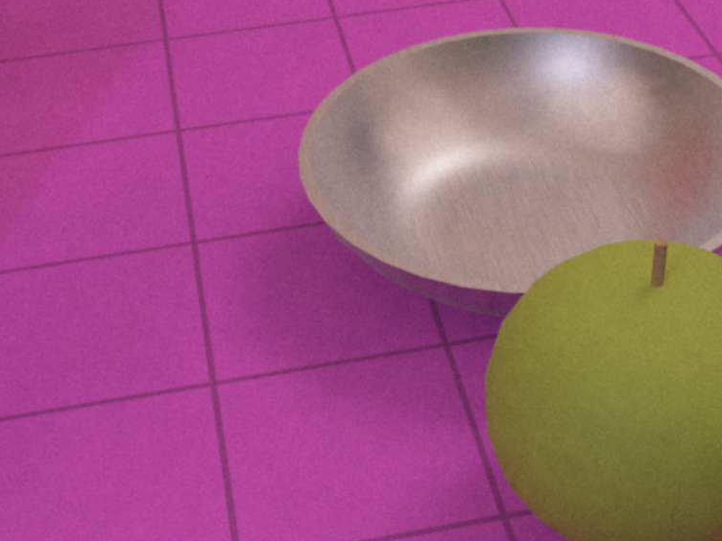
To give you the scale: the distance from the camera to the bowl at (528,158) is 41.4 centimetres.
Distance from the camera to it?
41.4 centimetres
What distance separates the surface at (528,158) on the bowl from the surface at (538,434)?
16 centimetres
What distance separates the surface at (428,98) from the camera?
41.6 centimetres
